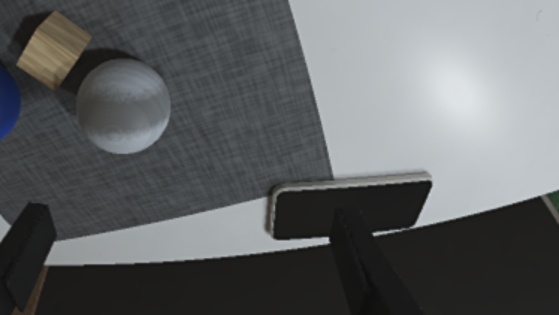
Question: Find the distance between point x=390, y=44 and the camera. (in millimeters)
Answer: 245 millimetres.

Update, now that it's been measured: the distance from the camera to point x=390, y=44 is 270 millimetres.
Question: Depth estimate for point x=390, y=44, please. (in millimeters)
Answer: 270 millimetres.

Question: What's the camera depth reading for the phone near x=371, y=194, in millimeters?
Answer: 360 millimetres.

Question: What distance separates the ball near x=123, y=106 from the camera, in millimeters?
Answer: 210 millimetres.

